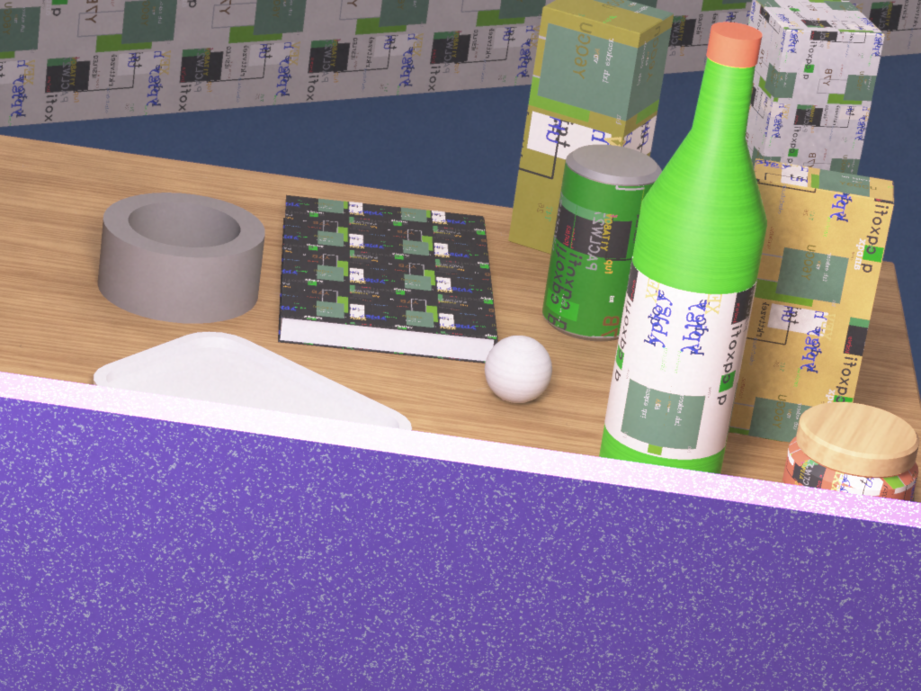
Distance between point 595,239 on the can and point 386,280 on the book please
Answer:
approximately 0.15m
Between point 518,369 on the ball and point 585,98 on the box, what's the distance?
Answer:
approximately 0.28m
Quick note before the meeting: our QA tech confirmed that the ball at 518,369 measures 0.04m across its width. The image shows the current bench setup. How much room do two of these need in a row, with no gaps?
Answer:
0.08m
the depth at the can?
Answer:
approximately 1.89m
